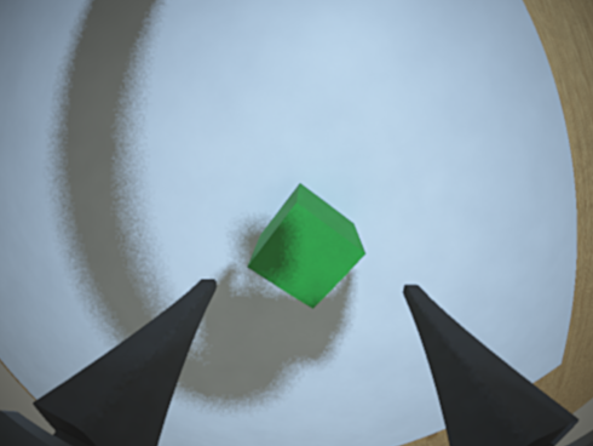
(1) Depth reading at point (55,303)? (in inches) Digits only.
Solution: 9.9
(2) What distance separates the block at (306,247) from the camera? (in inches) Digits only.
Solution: 6
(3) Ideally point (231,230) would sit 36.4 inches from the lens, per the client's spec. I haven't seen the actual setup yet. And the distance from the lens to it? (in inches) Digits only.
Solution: 8.1
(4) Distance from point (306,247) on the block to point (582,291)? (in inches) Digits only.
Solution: 81.7
